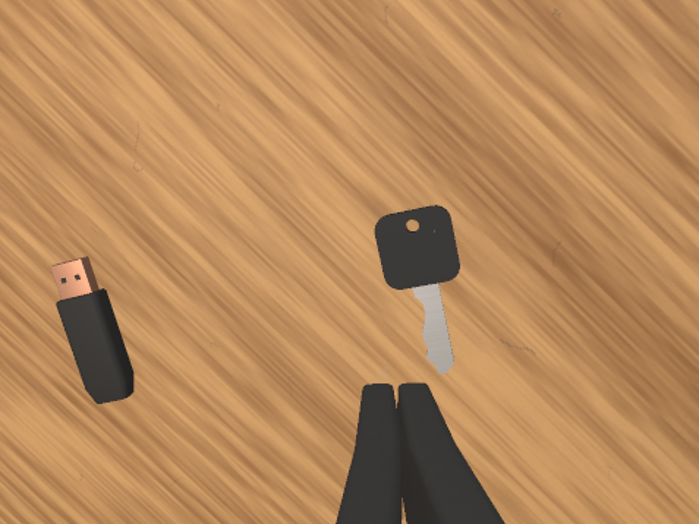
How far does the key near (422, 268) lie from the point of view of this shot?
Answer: The camera is 18.3cm from the key near (422, 268).
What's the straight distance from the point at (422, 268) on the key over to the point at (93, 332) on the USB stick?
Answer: roughly 11cm
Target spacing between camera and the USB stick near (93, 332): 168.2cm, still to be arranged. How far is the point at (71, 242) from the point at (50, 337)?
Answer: Around 3.6cm.
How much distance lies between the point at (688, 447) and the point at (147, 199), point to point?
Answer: Around 18.6cm.
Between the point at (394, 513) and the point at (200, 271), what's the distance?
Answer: They're about 13.2cm apart.
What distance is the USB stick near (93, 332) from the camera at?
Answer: Looks like 19.8cm.
